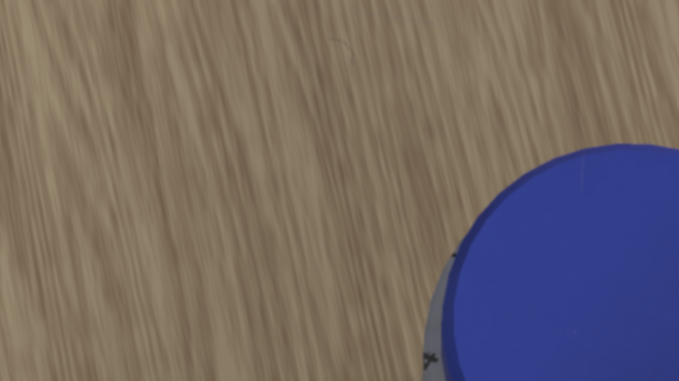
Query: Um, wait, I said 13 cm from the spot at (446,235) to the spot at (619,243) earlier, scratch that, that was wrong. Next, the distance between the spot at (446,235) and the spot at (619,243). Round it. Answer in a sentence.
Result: A string stretched from the spot at (446,235) to the spot at (619,243) would measure 16 cm.
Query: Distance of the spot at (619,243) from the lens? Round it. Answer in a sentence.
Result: The distance between the lens and the spot at (619,243) is 58 cm.
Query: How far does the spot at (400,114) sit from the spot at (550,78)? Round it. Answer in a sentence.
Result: In the real scene, the spot at (550,78) and the spot at (400,114) are separated by 4 cm, point to point.
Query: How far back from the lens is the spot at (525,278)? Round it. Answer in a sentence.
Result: Along the camera's viewing axis, the spot at (525,278) is 58 cm out.
